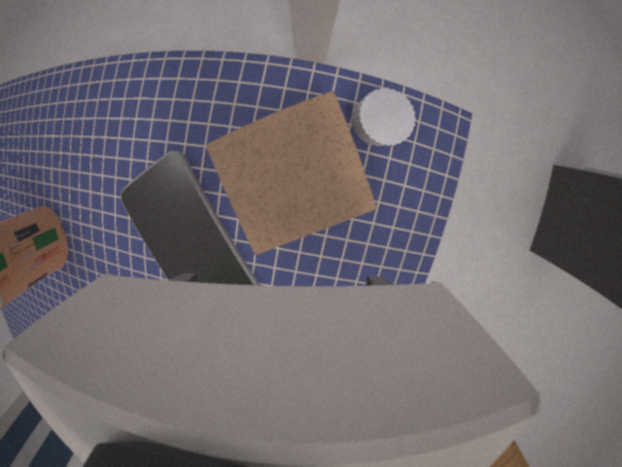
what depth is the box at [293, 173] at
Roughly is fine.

15 cm.

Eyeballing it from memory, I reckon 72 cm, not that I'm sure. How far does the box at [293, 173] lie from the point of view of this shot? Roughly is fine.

15 cm.

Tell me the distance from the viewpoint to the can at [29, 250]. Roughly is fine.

14 cm.

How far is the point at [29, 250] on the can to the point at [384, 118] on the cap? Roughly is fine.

32 cm.

